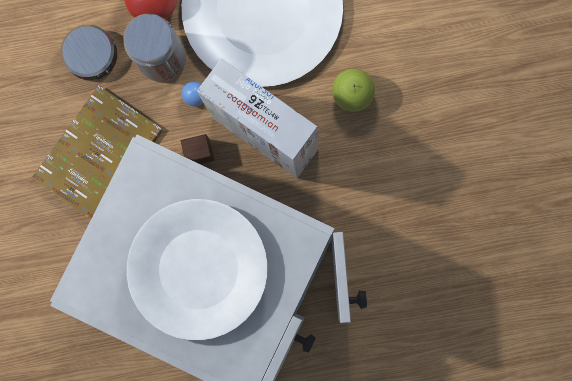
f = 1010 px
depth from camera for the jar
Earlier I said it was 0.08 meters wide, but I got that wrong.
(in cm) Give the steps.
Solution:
True span ≈ 7.7 cm
Edges: (133, 62), (176, 33)
Span in pixels = √((176 − 133)² + (62 − 33)²) = 52 px
Distance = focal length × true span ÷ span in pixels = 1010 × 7.7 ÷ 52 = 149.6 cm
